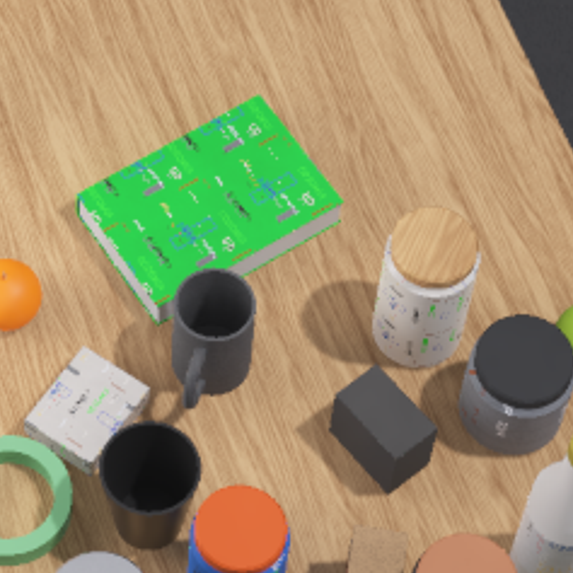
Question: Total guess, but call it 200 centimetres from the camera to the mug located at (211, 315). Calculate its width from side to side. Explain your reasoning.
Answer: Depth ≈ 206.9 cm
Edges: (172, 339), (252, 339)
Apparent size = 252 - 172 = 80 px
Focal length ≈ 2590 px
Physical size = depth · apparent size / focal length = 206.9 · 80 / 2590 = 6.4 cm
